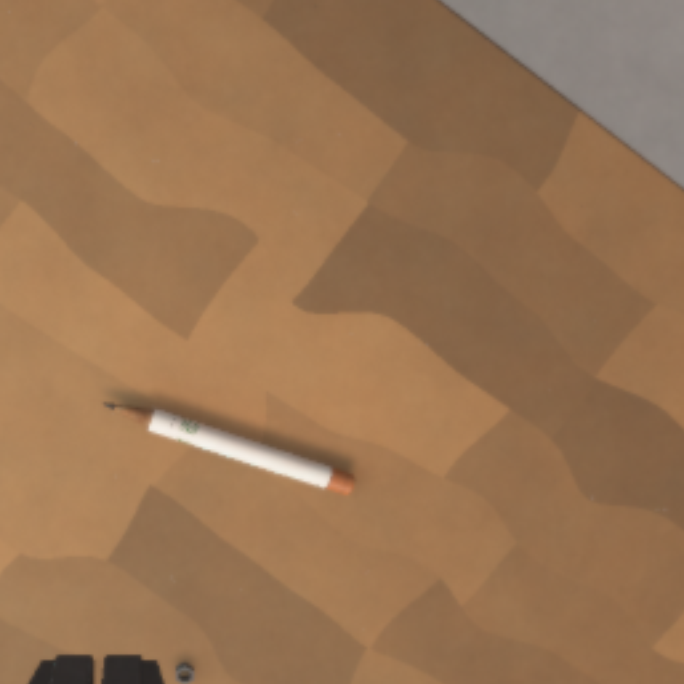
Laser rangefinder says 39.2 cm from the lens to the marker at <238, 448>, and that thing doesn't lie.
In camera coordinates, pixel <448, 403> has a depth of 42.2 cm.
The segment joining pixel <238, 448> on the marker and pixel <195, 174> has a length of 13.2 cm.
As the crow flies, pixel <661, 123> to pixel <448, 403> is 90.1 cm.
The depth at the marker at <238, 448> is 39.2 cm.
